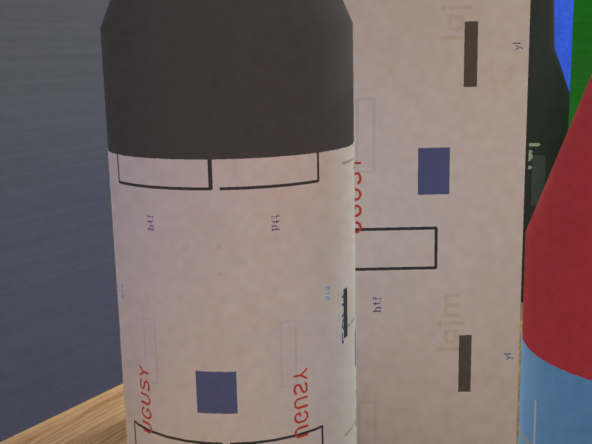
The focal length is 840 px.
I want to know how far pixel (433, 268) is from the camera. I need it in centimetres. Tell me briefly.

Somewhere near 35.6 cm.

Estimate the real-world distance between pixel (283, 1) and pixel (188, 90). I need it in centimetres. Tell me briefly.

Roughly 3.5 cm.

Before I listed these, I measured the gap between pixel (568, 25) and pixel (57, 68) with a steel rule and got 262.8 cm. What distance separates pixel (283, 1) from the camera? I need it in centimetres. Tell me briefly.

22.4 cm from the camera.

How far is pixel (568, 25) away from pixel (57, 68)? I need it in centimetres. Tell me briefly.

Straight line: 262.8 cm.

